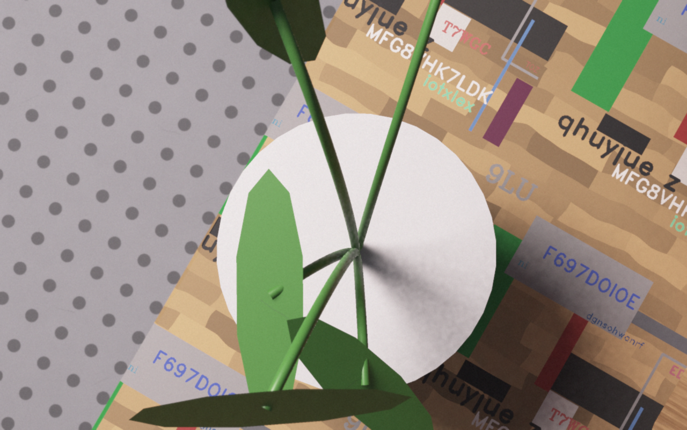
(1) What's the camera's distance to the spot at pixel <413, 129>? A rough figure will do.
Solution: The distance between the lens and the spot at pixel <413, 129> is 66cm.
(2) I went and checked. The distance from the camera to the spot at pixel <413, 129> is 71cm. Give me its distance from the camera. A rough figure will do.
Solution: The distance from the camera to the spot at pixel <413, 129> is 71cm.
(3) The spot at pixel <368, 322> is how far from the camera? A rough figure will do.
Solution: The camera is separated from the spot at pixel <368, 322> by 70cm.
